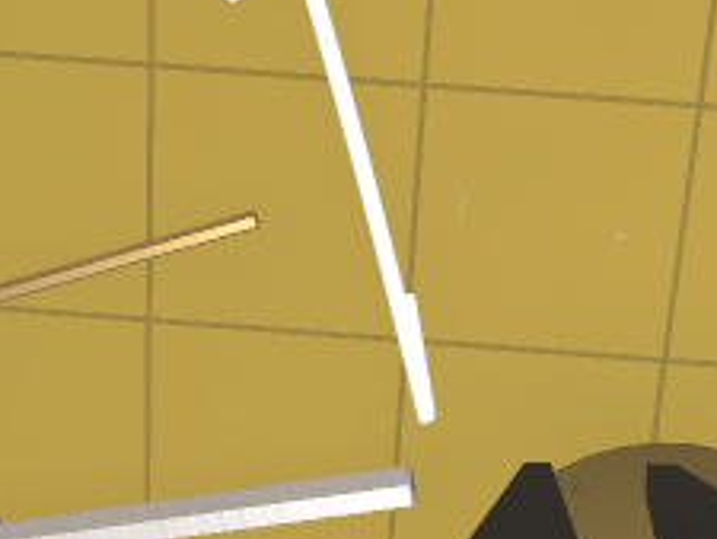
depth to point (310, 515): 237 millimetres
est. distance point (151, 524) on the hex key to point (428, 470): 53 millimetres
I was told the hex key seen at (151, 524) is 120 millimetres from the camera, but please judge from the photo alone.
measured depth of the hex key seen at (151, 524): 240 millimetres
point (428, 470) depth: 240 millimetres
